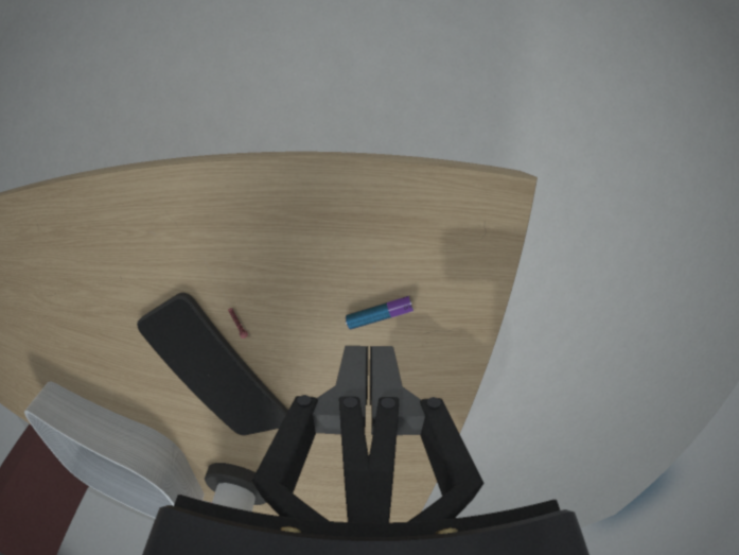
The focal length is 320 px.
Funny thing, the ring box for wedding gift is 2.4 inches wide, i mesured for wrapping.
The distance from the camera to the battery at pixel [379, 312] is 7.9 inches.
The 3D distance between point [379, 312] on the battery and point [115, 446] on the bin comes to 14 inches.
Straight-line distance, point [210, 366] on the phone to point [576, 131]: 45.8 inches.
